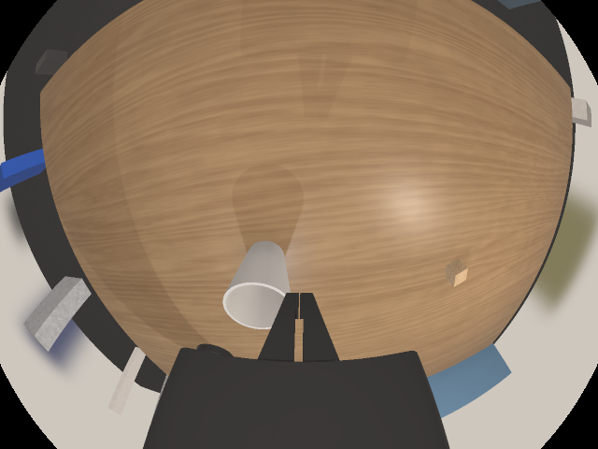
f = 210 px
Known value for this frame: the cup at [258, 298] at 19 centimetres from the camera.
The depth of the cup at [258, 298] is 19 centimetres.
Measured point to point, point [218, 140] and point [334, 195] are 12.2 centimetres apart.
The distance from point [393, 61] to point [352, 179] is 12.9 centimetres.
